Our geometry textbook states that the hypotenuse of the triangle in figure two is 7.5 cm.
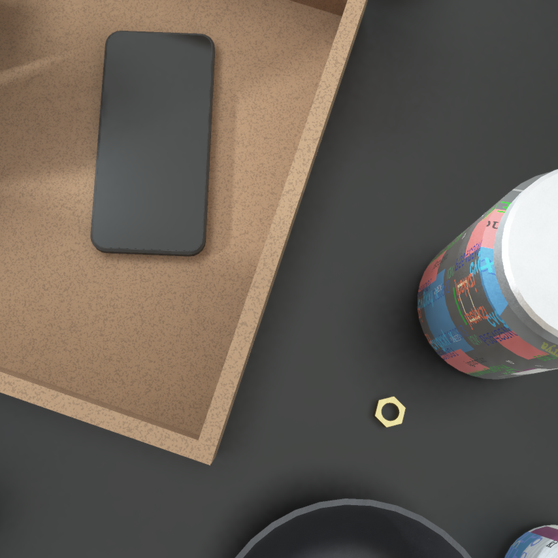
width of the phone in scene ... 6.9 cm
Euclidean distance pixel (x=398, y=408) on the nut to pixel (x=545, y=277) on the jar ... 15.4 cm
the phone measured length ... 14.5 cm
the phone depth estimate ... 48.6 cm
